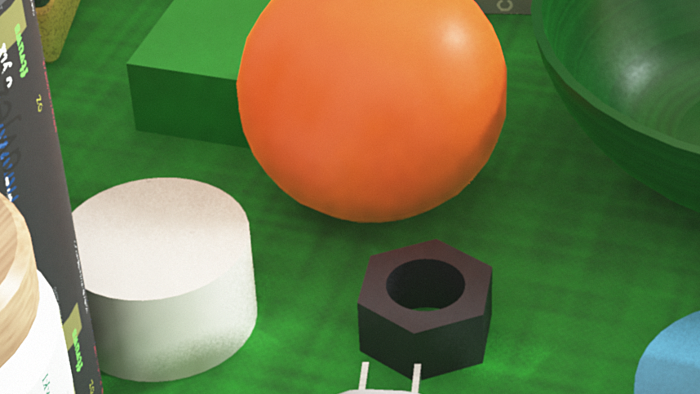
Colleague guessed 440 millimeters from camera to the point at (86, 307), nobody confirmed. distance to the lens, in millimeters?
405 millimeters
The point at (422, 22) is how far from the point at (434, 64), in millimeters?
12 millimeters
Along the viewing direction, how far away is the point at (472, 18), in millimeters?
456 millimeters
